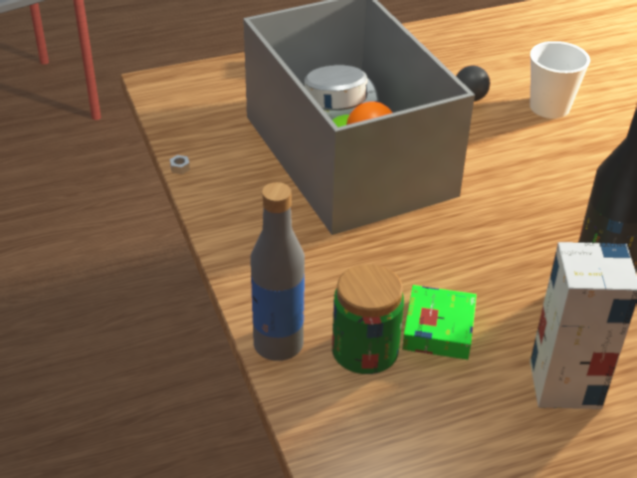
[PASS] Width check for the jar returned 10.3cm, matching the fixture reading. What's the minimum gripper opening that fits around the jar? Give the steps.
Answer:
Physical size = 10.3 cm, as given
So the width is 10.3 cm.
